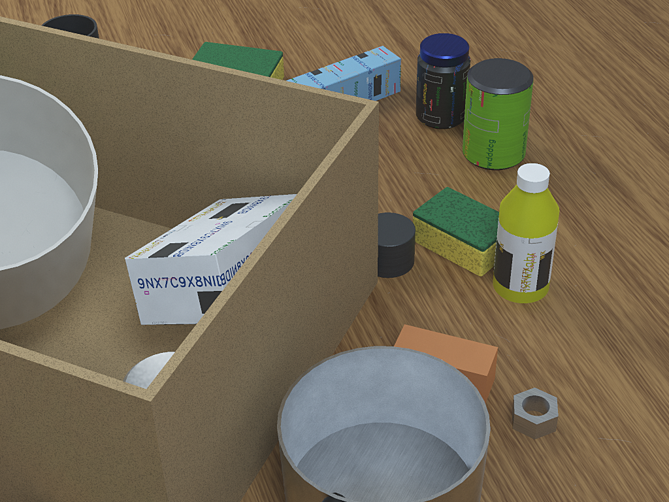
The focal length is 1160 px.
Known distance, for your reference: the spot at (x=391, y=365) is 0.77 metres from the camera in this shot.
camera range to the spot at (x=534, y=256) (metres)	0.869
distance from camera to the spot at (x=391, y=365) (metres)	0.77
